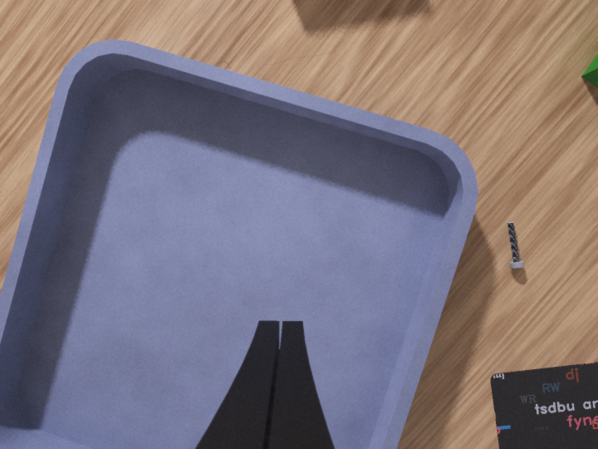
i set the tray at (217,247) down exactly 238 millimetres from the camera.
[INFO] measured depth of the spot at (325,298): 235 millimetres
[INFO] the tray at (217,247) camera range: 238 millimetres
